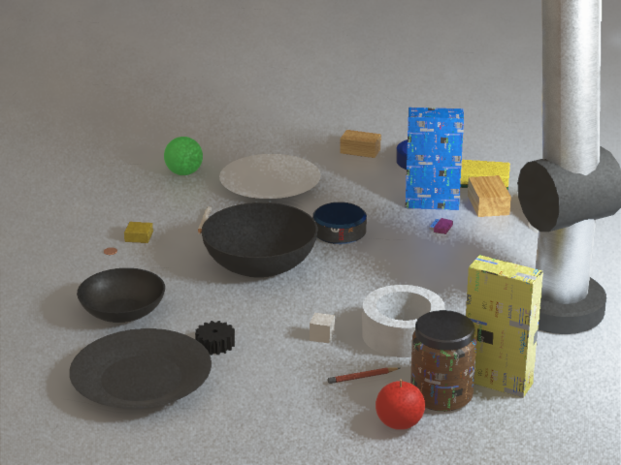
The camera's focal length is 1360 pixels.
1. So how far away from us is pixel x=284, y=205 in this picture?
2.11 m
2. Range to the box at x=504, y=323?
1.73 m
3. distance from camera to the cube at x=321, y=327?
1.87 m
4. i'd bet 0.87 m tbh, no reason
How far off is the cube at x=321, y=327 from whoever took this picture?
1.87 m
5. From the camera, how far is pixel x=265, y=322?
1.93 m
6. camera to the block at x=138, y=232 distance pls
2.12 m
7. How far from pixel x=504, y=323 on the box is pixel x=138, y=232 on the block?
0.66 m
